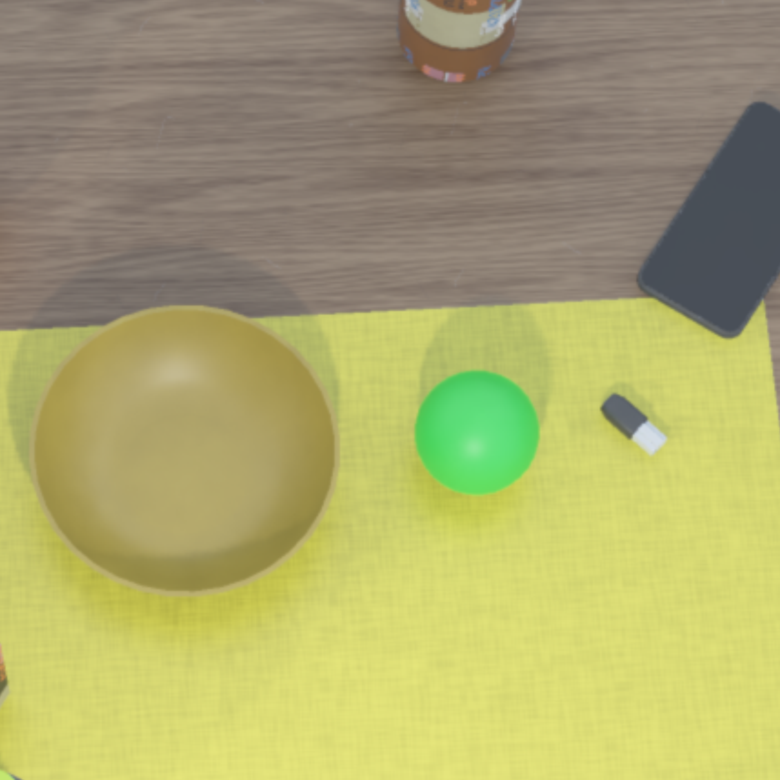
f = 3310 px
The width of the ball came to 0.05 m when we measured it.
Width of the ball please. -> Width-wise, the ball comes in at 0.05 m.
